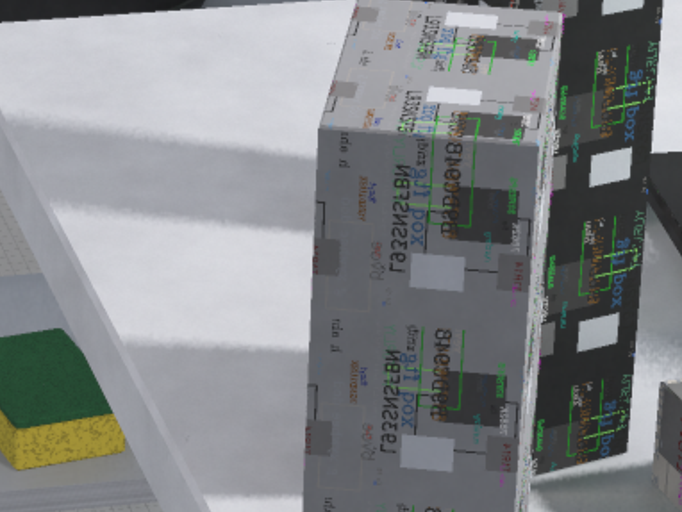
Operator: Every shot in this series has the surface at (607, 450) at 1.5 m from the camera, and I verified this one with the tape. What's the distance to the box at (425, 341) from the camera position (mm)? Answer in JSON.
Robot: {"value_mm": 1299}
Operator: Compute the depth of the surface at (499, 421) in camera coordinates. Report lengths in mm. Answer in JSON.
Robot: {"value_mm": 1308}
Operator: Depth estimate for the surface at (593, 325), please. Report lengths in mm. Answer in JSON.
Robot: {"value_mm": 1473}
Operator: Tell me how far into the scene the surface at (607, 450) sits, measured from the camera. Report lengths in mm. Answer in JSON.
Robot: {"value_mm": 1500}
